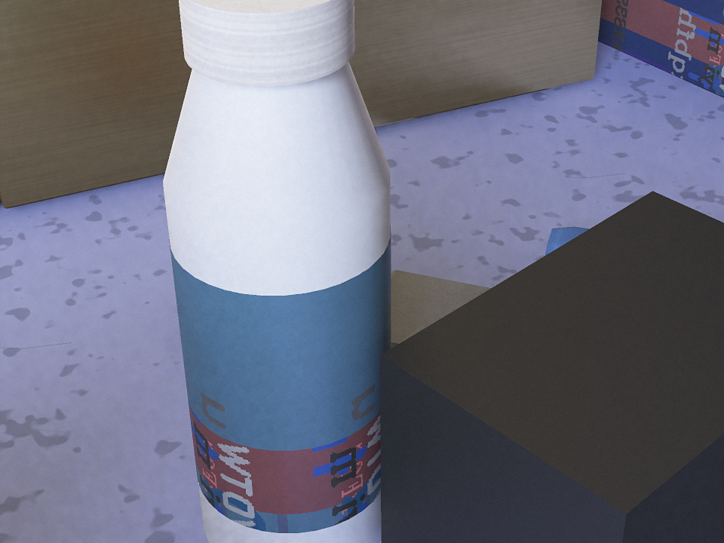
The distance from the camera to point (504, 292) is 0.253 meters.
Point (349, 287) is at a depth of 0.231 meters.
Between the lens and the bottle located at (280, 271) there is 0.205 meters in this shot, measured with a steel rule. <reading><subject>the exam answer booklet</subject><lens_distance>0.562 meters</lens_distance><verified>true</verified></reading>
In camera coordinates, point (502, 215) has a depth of 0.357 meters.
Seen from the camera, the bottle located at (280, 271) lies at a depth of 0.205 meters.
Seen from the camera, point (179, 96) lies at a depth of 0.362 meters.
